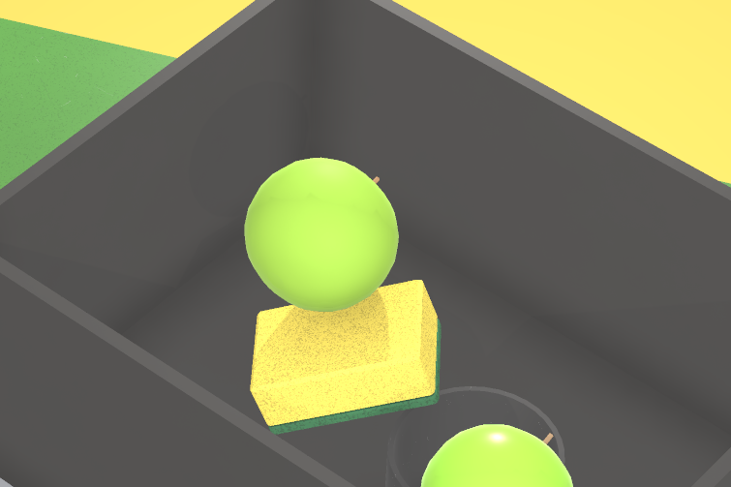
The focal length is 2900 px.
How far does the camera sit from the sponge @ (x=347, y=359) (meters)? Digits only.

1.51

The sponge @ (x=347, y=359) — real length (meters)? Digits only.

0.1

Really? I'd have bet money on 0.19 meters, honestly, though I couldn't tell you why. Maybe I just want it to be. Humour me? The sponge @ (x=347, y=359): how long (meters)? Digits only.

0.1

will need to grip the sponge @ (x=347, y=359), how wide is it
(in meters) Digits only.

0.06

